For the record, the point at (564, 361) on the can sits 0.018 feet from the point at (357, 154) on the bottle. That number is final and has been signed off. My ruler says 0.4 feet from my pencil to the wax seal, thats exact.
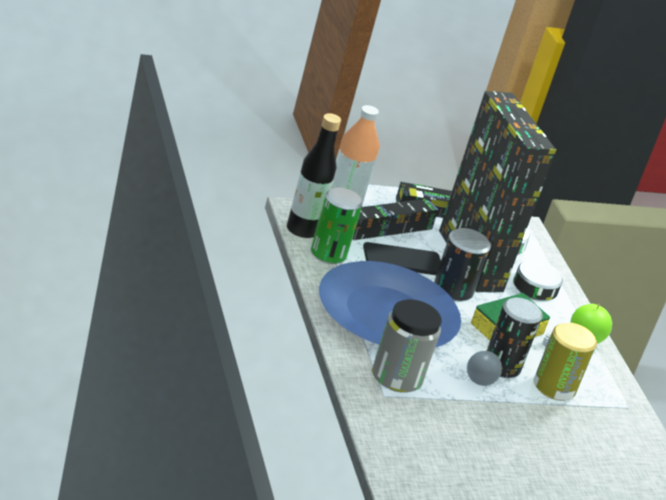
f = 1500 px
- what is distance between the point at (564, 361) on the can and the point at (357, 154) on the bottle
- 0.018 feet can't be right. It looks like about 1.8 feet.
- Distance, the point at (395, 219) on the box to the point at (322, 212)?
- Approximately 0.6 feet.
